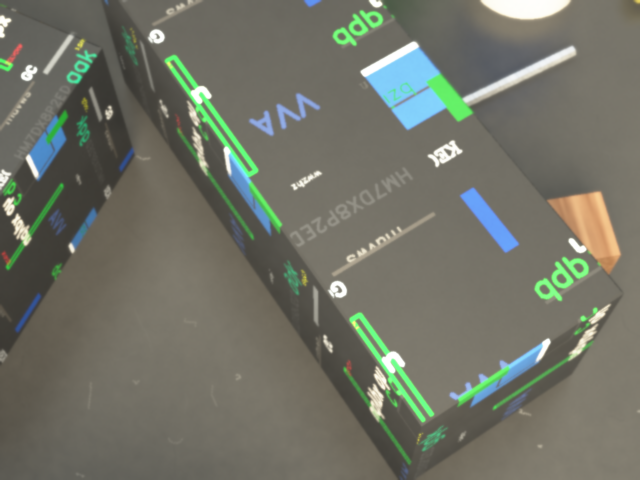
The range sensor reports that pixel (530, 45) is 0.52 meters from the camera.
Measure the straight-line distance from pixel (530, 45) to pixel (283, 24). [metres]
0.15 meters

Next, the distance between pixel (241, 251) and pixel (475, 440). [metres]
0.12 meters

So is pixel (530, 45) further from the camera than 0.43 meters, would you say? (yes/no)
yes

